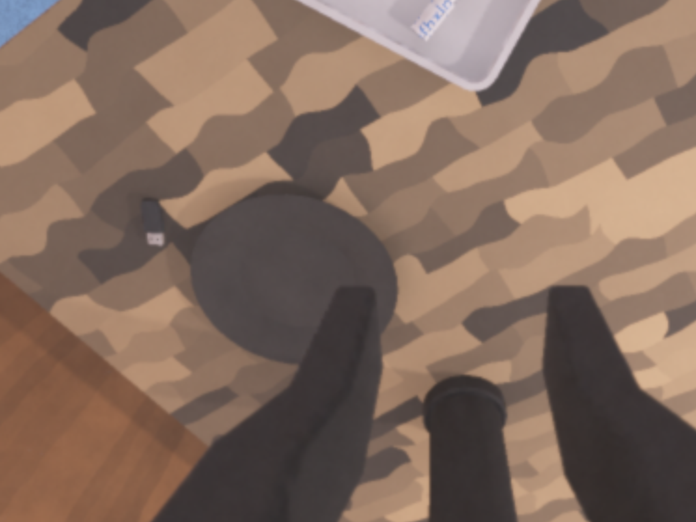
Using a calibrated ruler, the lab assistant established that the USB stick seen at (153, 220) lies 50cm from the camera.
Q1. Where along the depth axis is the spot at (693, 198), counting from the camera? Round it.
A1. 41cm.

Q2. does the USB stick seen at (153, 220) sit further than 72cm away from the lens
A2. Nope.

